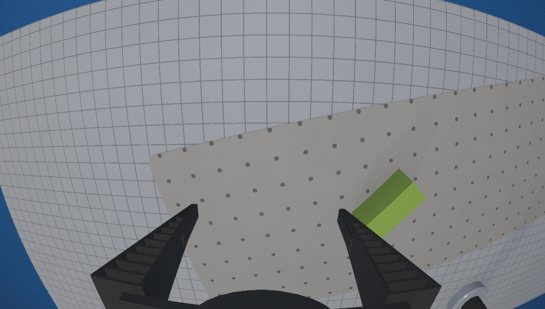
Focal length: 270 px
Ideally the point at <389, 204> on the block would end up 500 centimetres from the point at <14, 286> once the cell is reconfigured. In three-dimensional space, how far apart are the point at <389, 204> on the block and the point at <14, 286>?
~259.5 centimetres
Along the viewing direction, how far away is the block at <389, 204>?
~27.9 centimetres
